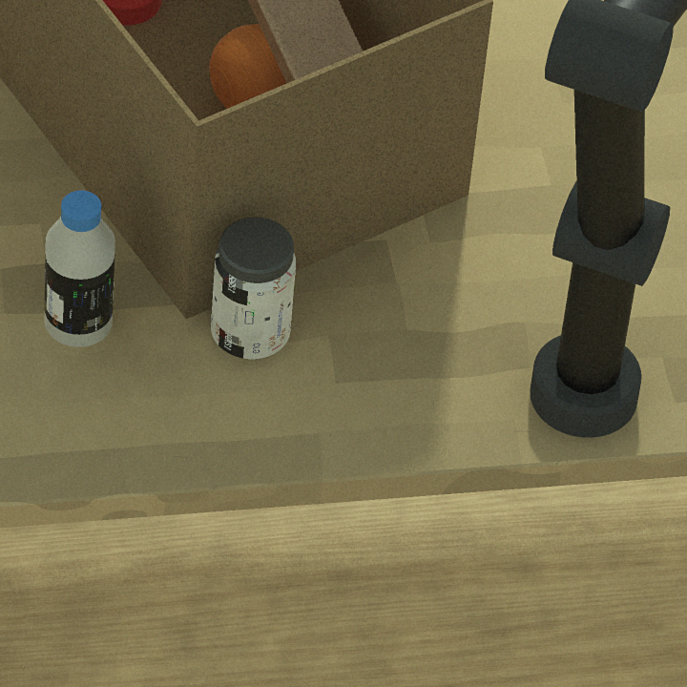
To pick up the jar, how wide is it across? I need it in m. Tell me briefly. Something like 0.06 m.
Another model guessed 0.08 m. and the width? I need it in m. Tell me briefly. About 0.06 m.
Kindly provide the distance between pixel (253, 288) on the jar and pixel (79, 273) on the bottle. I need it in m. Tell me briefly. About 0.13 m apart.
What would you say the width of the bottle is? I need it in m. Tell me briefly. 0.05 m or so.
